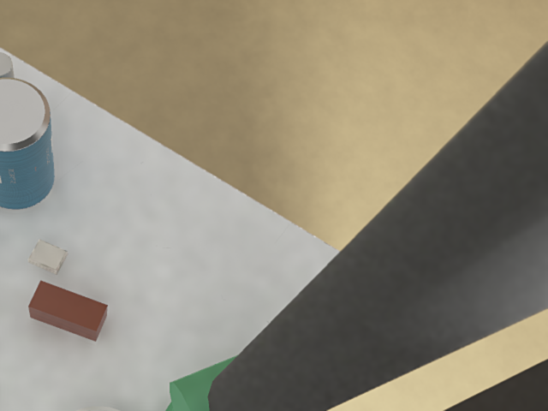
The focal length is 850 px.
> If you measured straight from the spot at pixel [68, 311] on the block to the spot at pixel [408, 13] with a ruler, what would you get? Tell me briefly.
My estimate is 1.548 m.
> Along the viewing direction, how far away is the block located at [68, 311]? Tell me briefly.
Roughly 0.703 m from the viewpoint.
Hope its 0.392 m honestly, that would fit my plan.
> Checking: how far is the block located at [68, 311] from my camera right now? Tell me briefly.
Approximately 0.703 m.
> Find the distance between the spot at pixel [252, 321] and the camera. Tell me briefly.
It's 0.766 m away.
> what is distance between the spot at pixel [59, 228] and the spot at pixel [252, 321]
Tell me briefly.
My estimate is 0.192 m.
